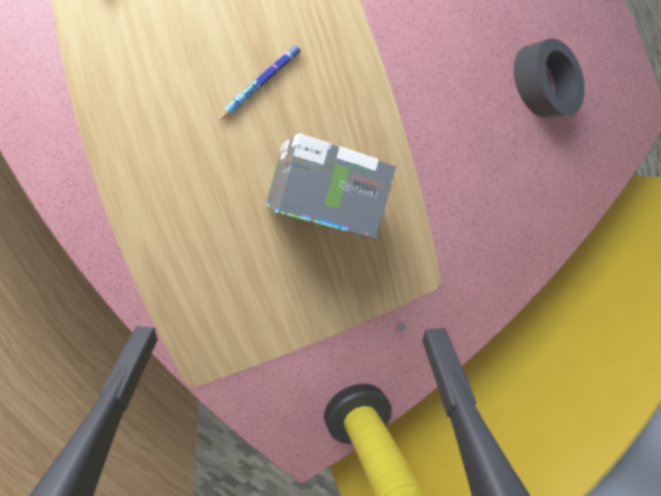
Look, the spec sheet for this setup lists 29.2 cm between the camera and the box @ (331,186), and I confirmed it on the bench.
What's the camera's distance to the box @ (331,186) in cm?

29.2 cm.

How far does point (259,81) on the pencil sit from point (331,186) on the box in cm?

~14.5 cm.

